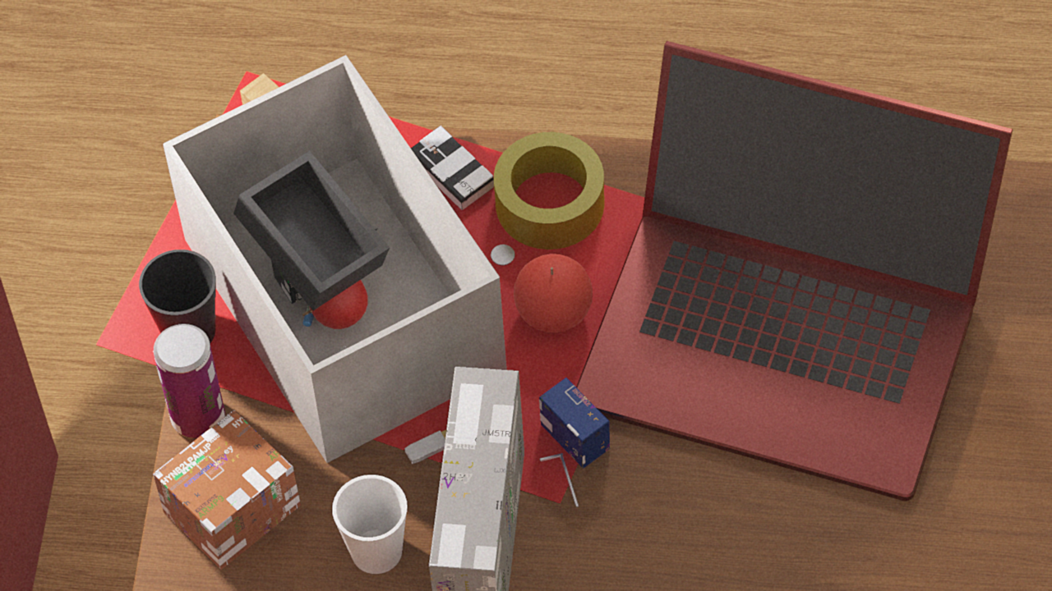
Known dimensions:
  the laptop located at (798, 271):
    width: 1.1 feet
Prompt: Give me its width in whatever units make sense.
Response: 1.1 feet

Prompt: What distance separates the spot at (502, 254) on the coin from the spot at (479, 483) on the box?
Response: 1.2 feet

